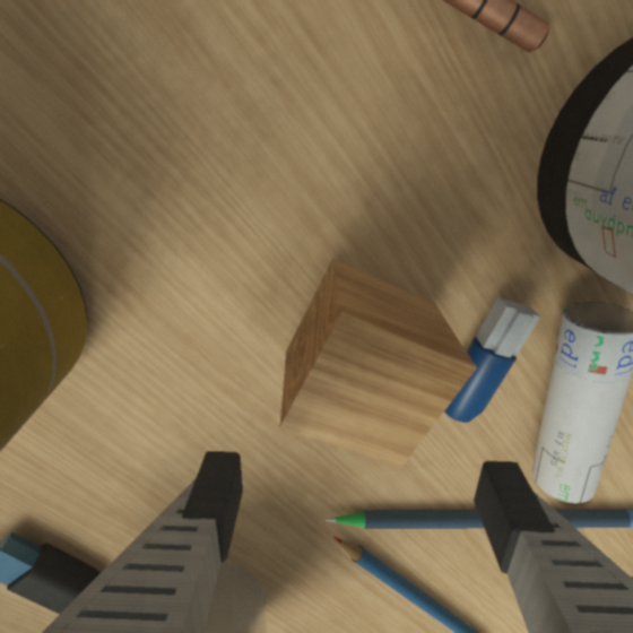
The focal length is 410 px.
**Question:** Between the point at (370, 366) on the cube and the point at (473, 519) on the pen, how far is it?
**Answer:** 11.6 centimetres

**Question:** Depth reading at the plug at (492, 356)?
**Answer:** 12.8 centimetres

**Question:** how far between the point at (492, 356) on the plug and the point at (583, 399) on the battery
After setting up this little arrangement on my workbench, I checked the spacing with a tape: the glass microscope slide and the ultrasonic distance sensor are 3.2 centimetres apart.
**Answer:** 3.1 centimetres

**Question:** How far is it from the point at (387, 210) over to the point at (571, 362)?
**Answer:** 7.3 centimetres

